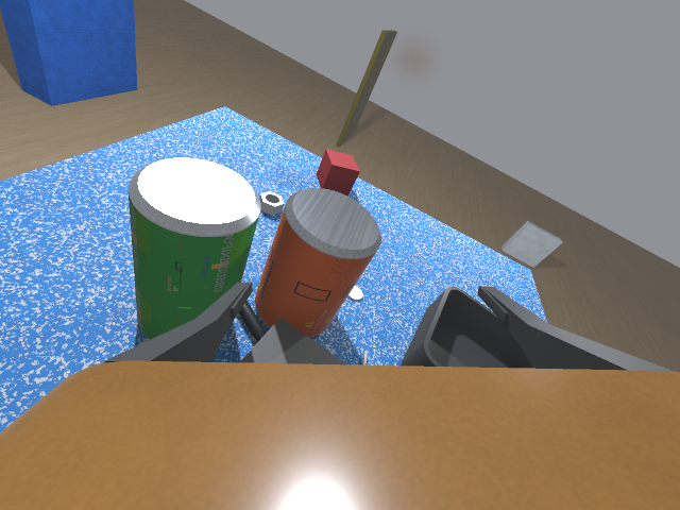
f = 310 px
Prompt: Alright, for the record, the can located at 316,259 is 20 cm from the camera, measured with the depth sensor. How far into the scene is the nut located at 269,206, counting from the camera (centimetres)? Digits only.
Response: 36.2

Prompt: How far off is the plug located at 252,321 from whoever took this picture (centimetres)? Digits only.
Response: 25

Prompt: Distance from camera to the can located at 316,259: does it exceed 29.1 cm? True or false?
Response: False.

